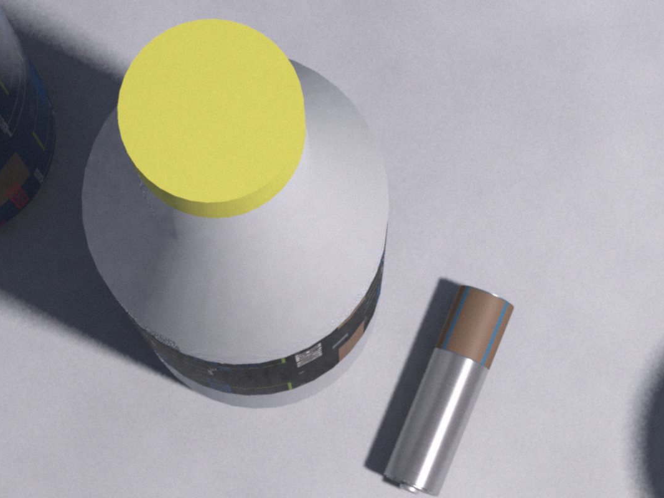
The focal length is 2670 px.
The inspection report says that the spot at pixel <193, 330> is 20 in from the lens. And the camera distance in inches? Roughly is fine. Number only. 20
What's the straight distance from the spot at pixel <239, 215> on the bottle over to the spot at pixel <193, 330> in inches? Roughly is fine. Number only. 3
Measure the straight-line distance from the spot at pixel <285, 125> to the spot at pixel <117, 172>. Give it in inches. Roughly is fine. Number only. 3
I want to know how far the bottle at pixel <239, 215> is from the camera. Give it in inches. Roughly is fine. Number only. 18
